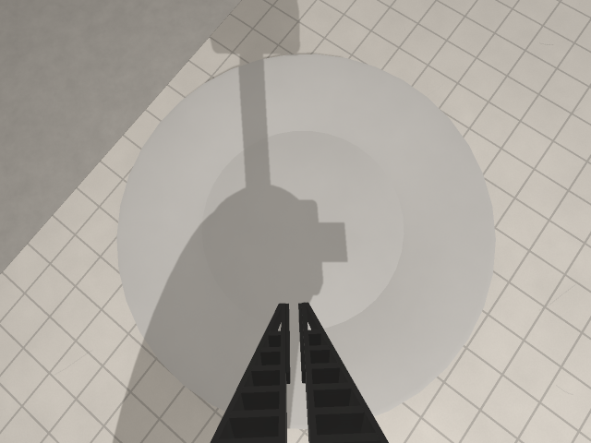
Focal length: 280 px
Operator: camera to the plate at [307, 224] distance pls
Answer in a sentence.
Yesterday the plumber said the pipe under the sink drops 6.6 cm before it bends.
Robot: Its depth is about 20.3 cm.
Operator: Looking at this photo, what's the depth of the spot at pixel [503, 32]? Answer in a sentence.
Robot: The camera is 22.5 cm from the spot at pixel [503, 32].
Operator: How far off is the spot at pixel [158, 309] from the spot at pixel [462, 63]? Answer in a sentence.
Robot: It comes to 29 cm.
